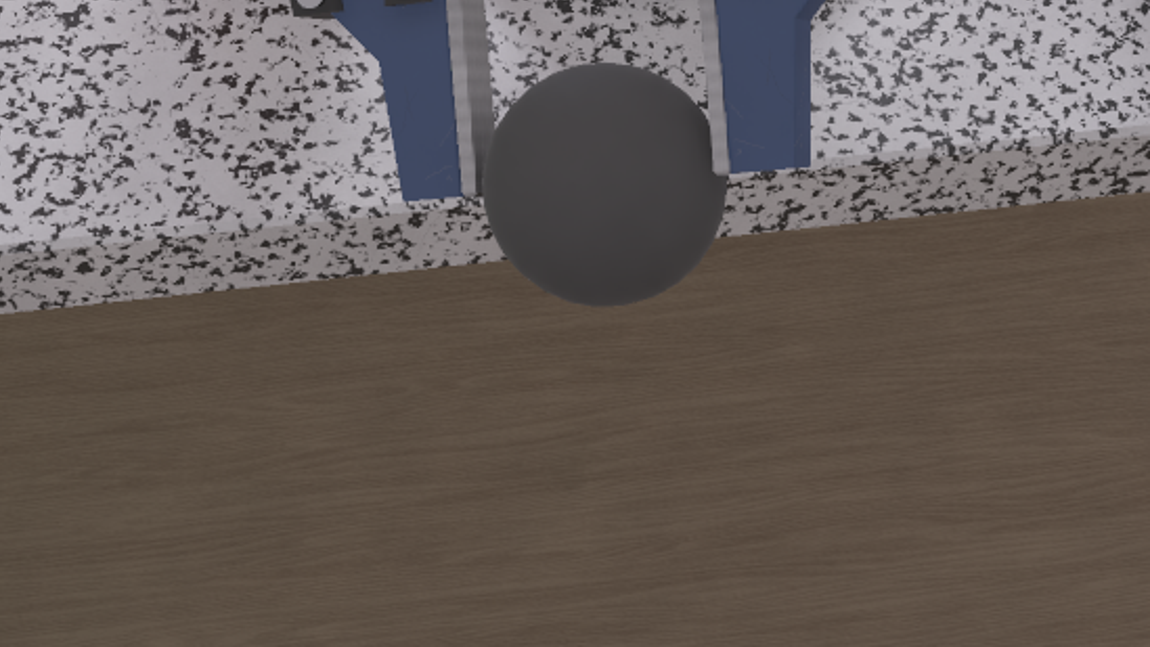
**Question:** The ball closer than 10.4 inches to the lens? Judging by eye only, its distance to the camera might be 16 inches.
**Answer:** No.

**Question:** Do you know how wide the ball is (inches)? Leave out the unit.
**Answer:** 1.3

